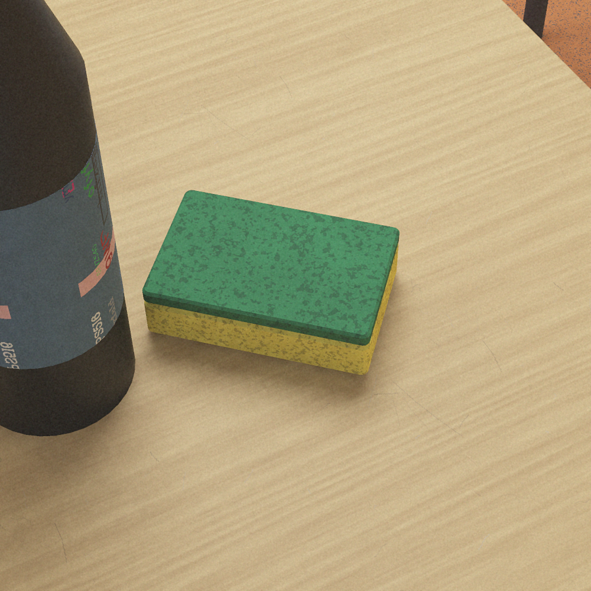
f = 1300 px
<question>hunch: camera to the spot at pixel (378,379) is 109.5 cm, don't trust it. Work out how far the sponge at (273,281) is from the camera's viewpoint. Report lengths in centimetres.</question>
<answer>47.5</answer>
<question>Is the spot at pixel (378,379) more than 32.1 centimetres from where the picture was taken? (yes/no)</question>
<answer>Yes.</answer>
